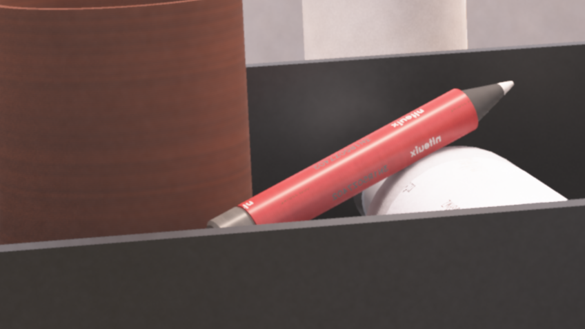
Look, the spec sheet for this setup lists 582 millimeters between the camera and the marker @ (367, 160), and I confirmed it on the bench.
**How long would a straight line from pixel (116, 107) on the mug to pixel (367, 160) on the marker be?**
It comes to 60 millimeters.

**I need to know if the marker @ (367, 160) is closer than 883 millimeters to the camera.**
Yes

